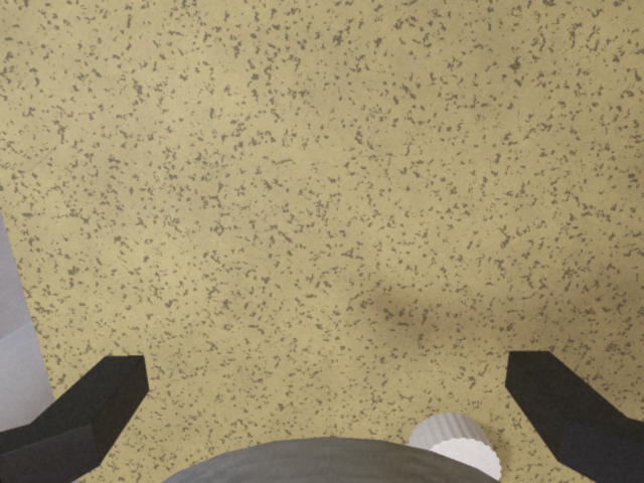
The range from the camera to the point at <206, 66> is 199 mm.
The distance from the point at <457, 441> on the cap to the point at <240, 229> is 170 mm.
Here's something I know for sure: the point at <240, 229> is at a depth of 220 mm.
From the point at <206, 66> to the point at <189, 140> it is 38 mm.
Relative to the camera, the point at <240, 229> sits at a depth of 220 mm.
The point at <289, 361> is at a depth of 239 mm.
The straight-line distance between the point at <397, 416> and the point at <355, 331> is 63 mm.
